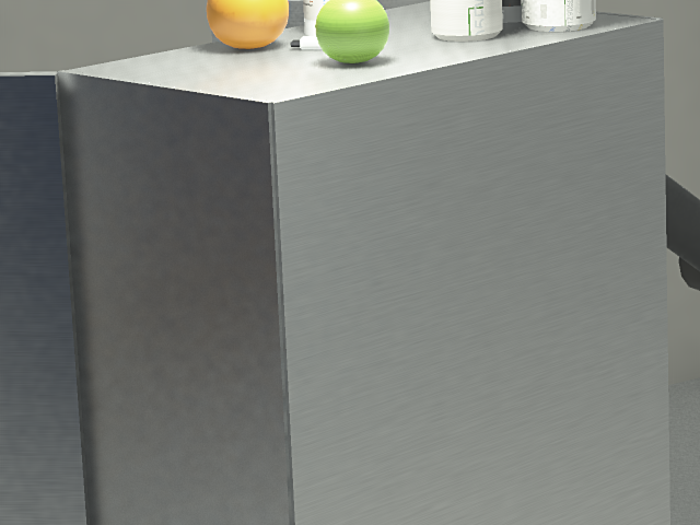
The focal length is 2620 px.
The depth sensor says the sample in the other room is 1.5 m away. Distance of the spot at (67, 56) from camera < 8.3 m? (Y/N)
Y
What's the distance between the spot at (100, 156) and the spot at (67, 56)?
approx. 3.32 m
